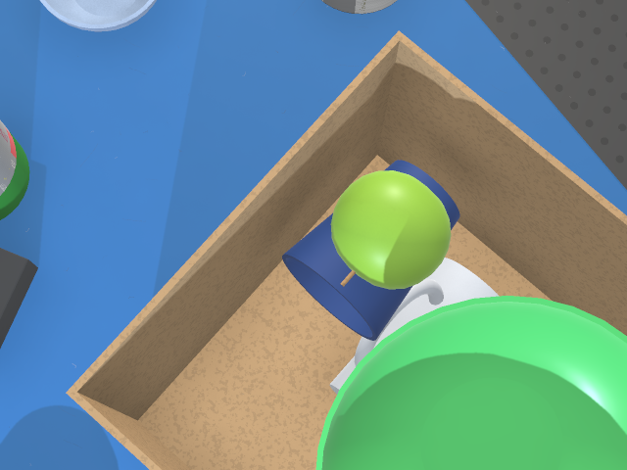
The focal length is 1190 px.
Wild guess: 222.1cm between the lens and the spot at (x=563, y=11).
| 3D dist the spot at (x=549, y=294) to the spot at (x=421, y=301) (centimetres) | 10.6 |
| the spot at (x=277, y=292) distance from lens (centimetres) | 83.1 |
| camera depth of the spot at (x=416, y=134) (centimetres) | 75.1 |
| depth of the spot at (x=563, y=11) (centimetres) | 189.6 |
